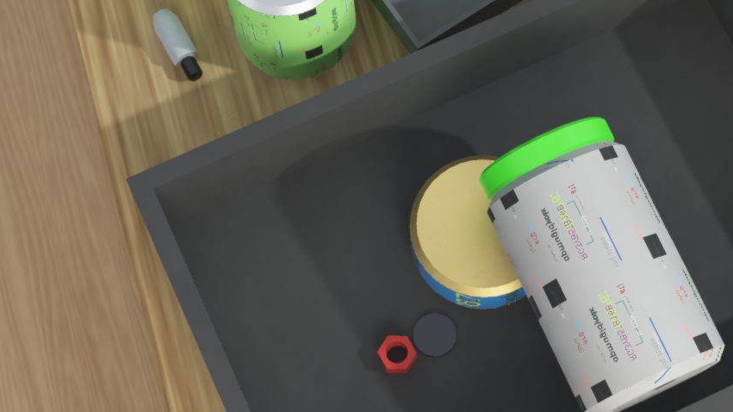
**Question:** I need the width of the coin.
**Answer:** ~1 inch

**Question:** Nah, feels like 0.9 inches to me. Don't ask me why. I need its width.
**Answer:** ~1 inch

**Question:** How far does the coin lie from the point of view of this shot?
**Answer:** ~47.2 inches

